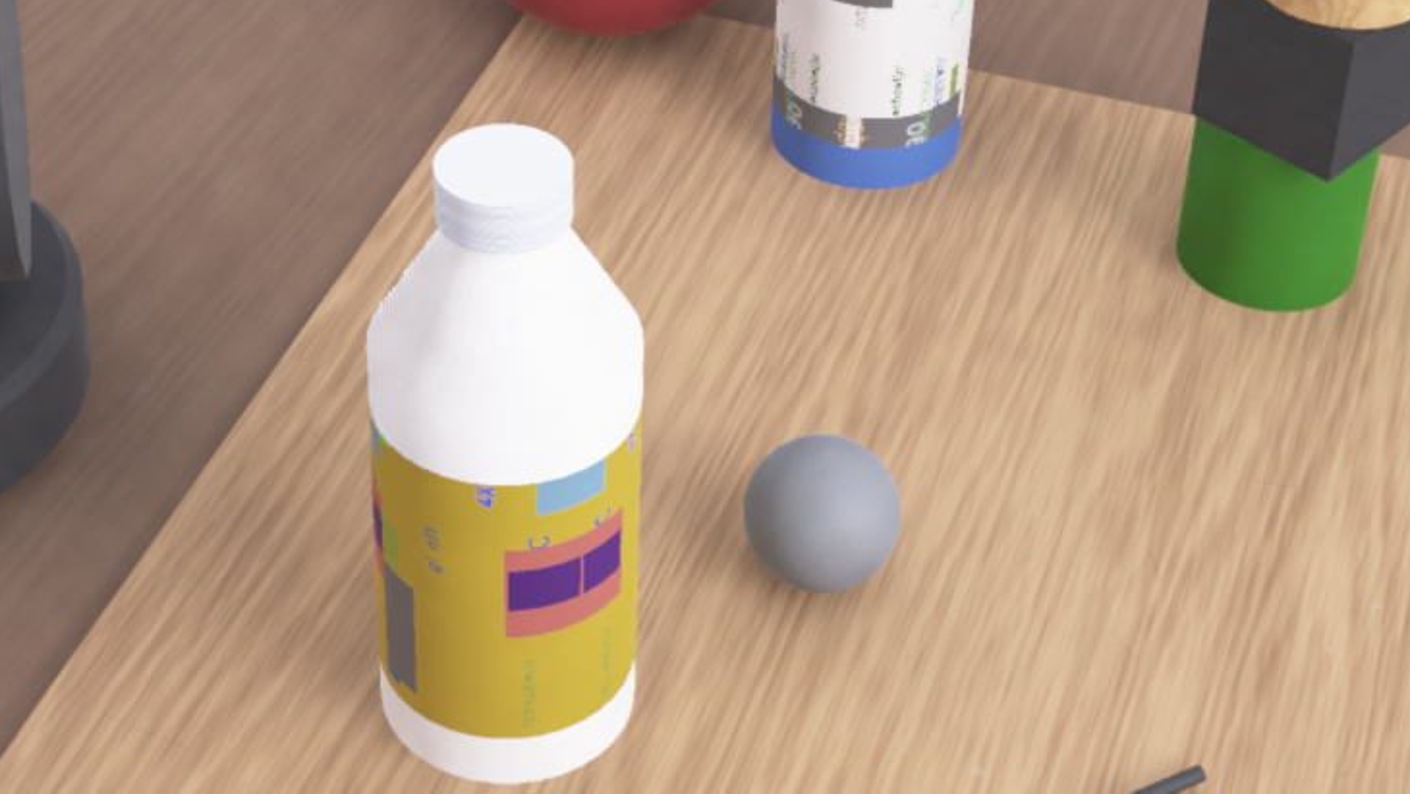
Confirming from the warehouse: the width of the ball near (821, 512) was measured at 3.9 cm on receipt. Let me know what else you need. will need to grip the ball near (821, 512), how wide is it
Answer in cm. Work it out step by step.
True span = 3.9 cm, as given
No estimate is needed, so the answer is 3.9 cm.
